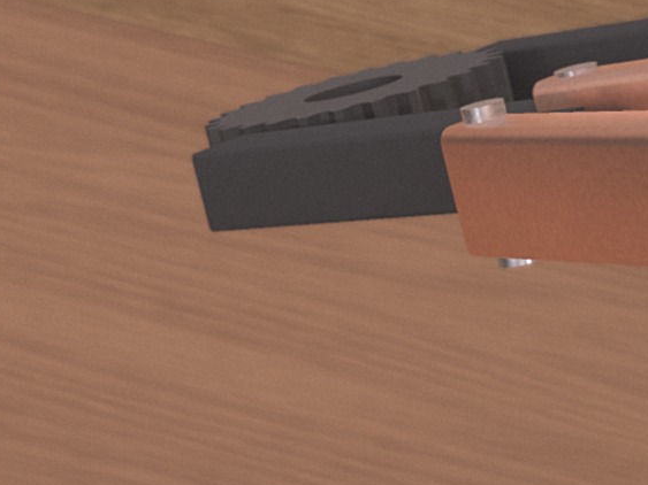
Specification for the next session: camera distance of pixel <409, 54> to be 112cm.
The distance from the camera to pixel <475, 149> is 31.9cm.
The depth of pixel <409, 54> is 172.1cm.
